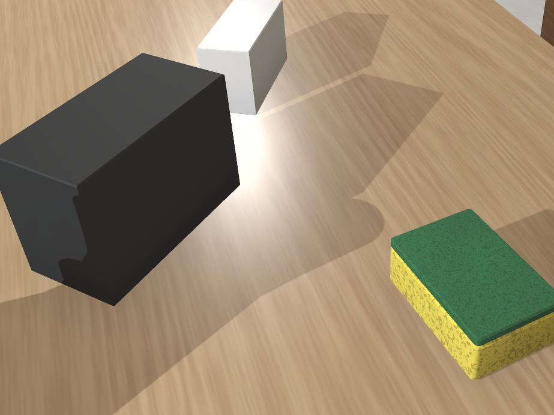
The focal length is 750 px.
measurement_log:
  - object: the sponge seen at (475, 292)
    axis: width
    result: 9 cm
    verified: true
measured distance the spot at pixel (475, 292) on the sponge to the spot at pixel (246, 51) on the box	39 cm
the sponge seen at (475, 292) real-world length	13 cm
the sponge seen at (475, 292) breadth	9 cm
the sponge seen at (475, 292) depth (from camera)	56 cm
